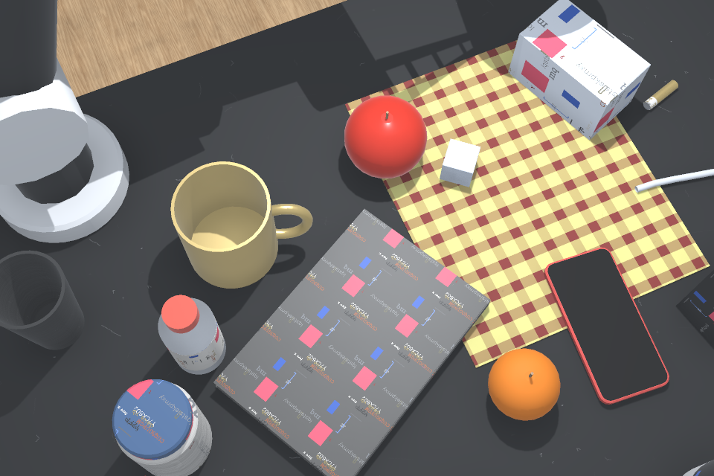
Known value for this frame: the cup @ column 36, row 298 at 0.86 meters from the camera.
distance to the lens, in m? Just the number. 0.86
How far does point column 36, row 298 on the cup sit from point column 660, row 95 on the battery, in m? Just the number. 0.674
